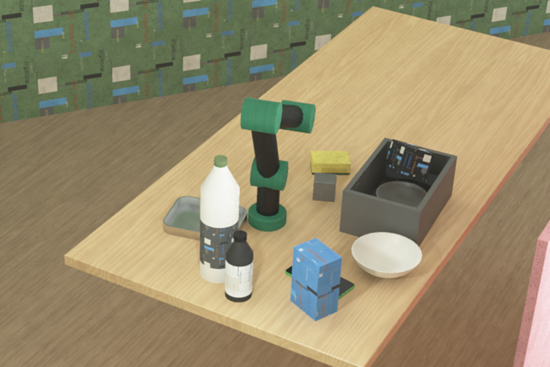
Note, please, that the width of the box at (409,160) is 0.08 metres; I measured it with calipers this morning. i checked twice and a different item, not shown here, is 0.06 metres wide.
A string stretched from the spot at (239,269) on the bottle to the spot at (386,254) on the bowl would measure 0.42 metres.
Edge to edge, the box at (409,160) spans 0.08 metres.
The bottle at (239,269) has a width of 0.06 metres.
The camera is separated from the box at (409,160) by 2.95 metres.
